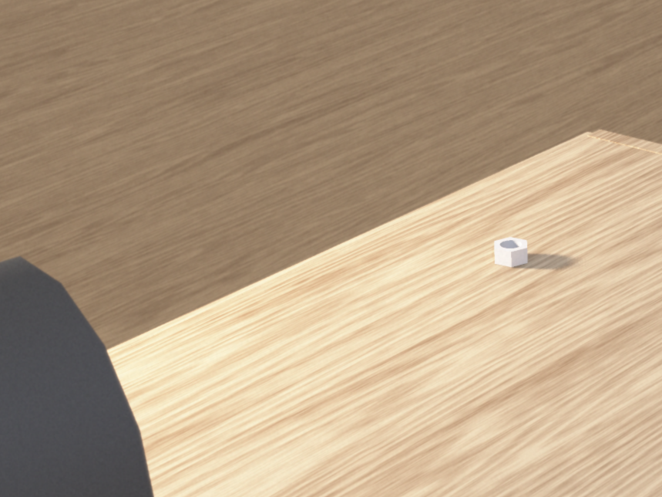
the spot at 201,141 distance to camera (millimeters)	4824
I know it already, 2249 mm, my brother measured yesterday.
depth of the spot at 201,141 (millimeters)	2249
